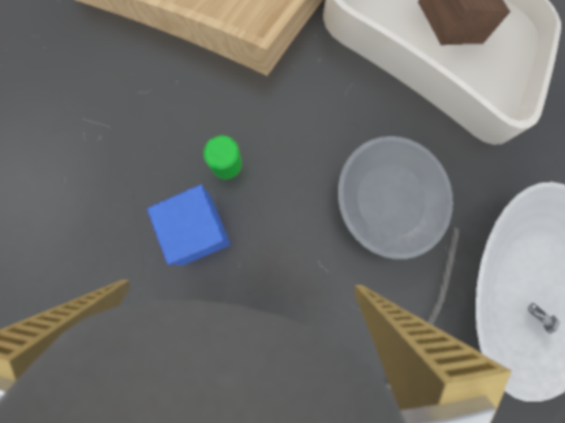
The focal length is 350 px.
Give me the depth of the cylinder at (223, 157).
The depth is 198 millimetres.
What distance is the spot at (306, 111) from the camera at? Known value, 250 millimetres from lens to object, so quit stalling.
The answer is 250 millimetres.
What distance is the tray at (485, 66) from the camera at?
Depth: 262 millimetres.
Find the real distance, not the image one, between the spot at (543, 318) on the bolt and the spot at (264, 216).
It comes to 237 millimetres.
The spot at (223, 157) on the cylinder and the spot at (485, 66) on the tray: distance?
It comes to 246 millimetres.
